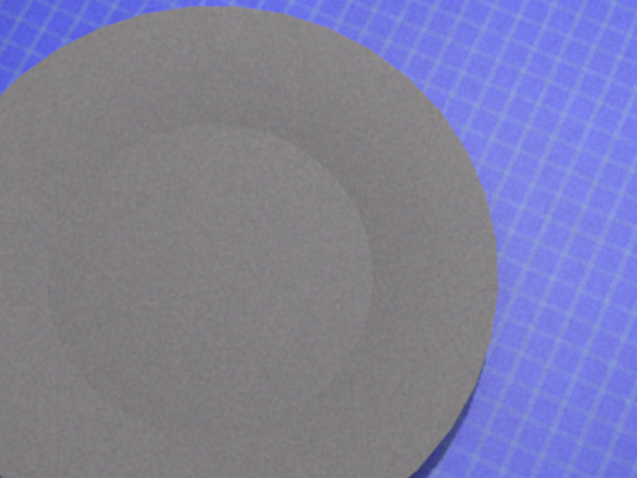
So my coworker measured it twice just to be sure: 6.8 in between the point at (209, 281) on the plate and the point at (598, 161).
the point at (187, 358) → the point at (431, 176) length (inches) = 4.9
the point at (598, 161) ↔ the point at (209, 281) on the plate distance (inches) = 6.8
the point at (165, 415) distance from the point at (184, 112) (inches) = 5.2
